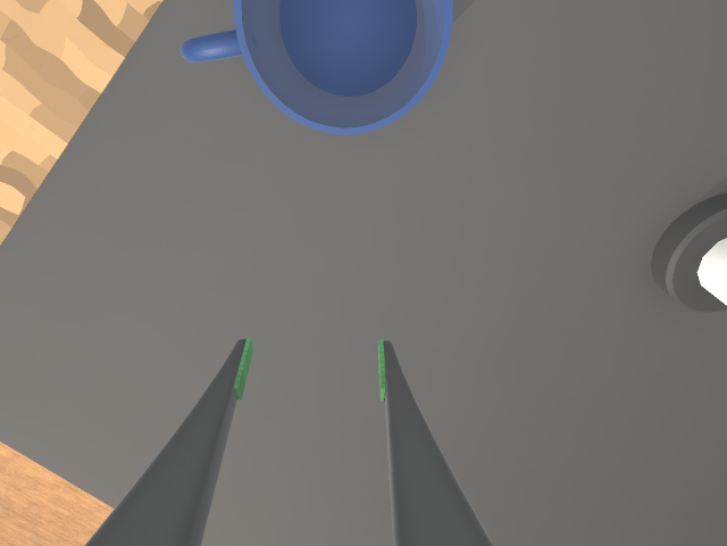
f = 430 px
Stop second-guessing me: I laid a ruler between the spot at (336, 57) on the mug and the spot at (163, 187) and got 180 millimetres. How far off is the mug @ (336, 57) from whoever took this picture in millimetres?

The mug @ (336, 57) has a depth from the camera of 316 millimetres.

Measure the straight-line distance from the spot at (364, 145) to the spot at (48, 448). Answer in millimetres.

In the real scene, the spot at (364, 145) and the spot at (48, 448) are separated by 530 millimetres, point to point.

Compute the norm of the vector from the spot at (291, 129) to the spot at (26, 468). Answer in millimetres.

From the spot at (291, 129) to the spot at (26, 468) it is 2543 millimetres.

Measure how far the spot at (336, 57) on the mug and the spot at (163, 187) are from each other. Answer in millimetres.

Measured point to point, the spot at (336, 57) on the mug and the spot at (163, 187) are 180 millimetres apart.

